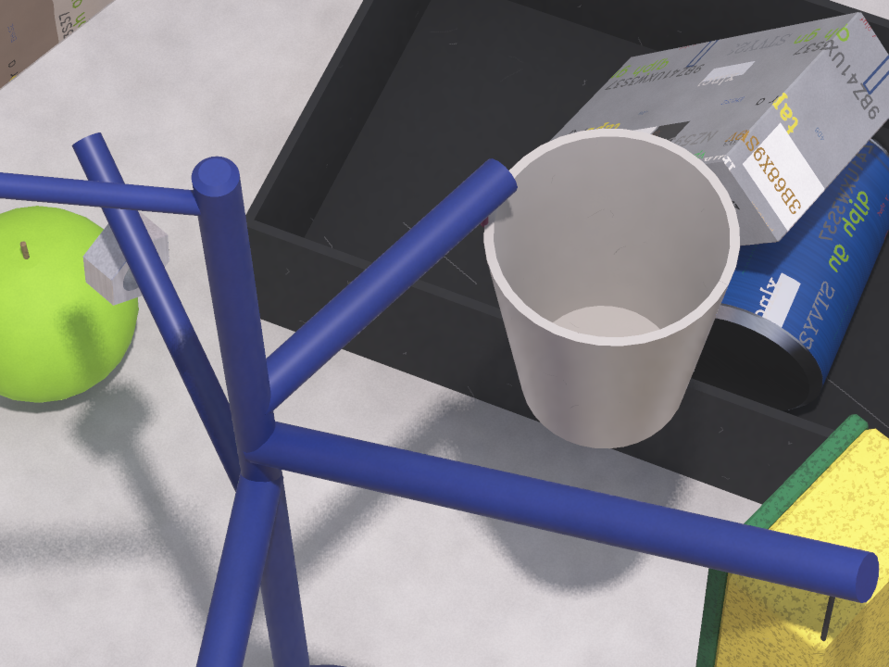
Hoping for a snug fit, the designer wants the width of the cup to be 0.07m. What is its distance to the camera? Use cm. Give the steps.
Physical size ~ 7.5 cm
Edges: (485, 236), (710, 328)
Apparent size = sqrt((710 - 485)**2 + (328 - 236)**2) = 243 px
Focal length ~ 3000 px
Depth = focal length * physical size / apparent size = 3000 * 7.5 / 243 = 92.6 cm
